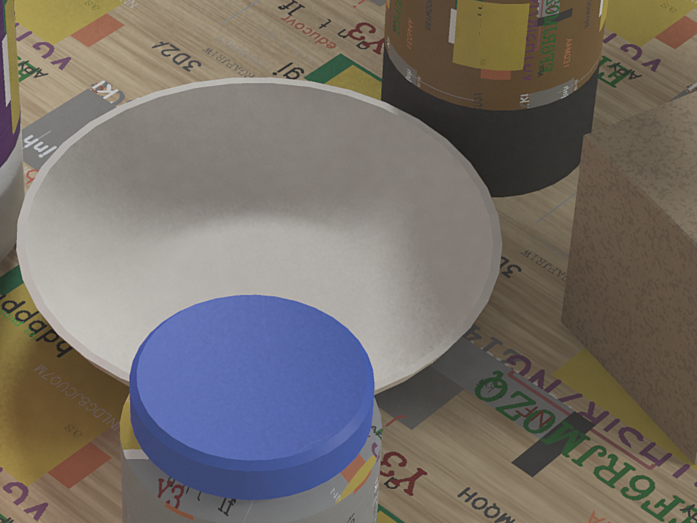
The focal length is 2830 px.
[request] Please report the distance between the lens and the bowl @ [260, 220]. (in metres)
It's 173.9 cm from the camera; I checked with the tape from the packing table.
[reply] 1.739 meters.
